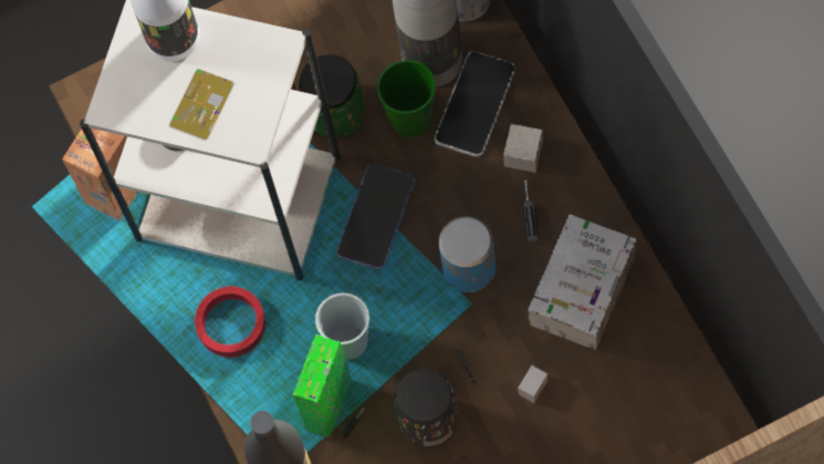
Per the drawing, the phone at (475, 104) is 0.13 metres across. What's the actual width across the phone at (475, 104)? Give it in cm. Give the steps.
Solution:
Real span ≈ 13.0 cm (your figure)
Answer: 13.0 cm
